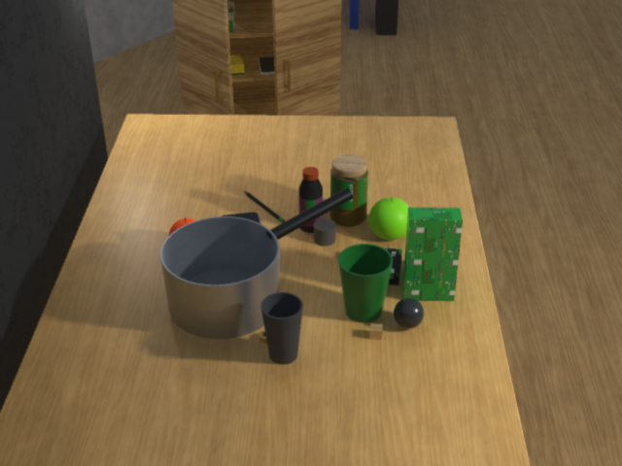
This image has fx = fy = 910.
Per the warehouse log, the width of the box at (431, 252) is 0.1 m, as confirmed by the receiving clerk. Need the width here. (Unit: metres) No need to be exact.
0.1
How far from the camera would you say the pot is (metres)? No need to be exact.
1.9
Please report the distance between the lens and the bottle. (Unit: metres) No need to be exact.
1.9
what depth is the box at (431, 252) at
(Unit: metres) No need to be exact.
1.7
